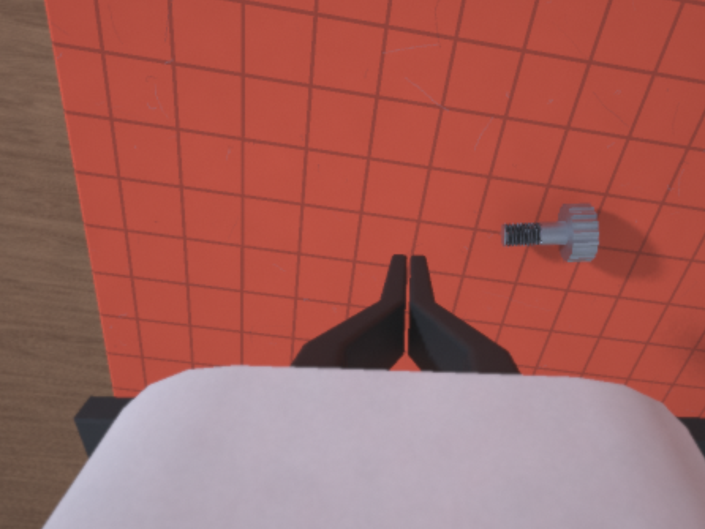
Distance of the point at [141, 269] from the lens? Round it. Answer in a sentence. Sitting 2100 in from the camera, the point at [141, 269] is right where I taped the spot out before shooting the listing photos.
2100 in can't be right. It looks like about 10 in.

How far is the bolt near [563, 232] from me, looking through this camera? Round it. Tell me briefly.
8 in or so.

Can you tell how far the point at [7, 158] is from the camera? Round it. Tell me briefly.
Close to 39 in.

